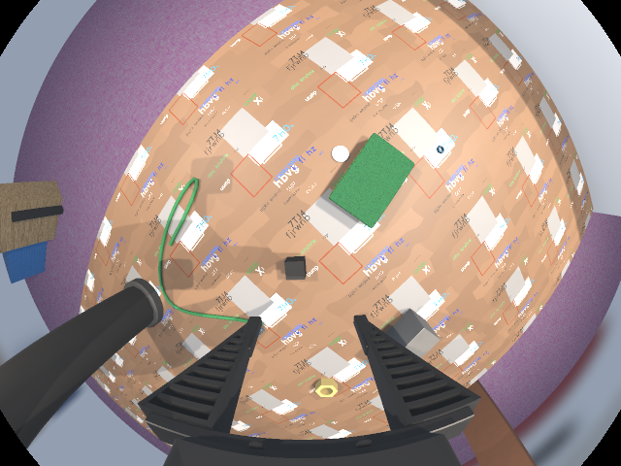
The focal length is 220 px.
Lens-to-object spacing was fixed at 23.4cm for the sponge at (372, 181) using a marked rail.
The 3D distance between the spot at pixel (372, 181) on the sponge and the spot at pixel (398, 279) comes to 13.5cm.
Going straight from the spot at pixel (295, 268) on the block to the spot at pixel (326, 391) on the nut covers 23.3cm.
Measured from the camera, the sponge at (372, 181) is 23.4cm away.
